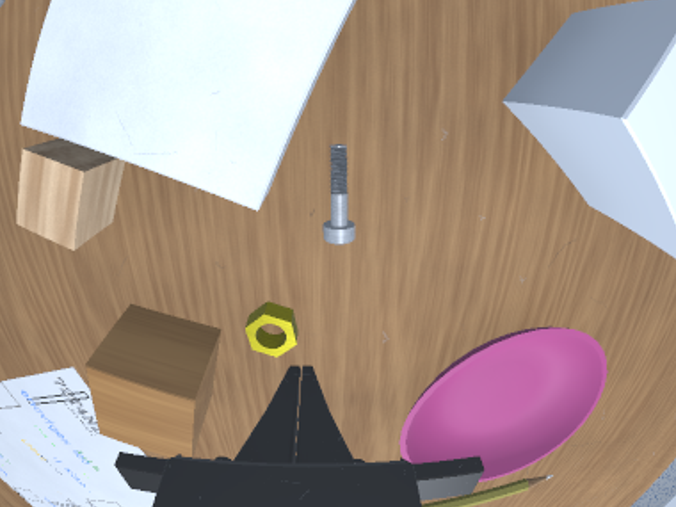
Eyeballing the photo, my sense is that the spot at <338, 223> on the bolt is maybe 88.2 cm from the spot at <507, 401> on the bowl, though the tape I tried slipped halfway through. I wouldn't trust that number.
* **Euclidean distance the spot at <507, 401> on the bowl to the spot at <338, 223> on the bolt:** 13.9 cm
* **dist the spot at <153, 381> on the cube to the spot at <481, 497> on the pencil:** 24.6 cm
